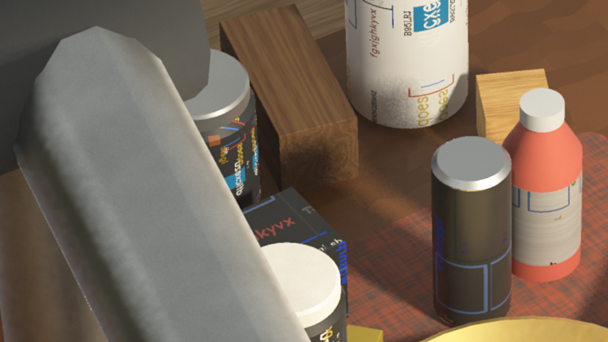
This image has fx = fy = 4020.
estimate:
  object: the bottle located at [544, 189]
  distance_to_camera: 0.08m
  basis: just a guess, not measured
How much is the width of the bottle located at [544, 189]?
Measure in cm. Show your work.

Depth ≈ 269.9 cm
Opposite edges: (512, 187), (581, 182)
Span in pixels = √((581 − 512)² + (187 − 182)²) = 69 px
True span = depth × span in pixels ÷ focal length = 269.9 × 69 ÷ 4020 = 4.6 cm
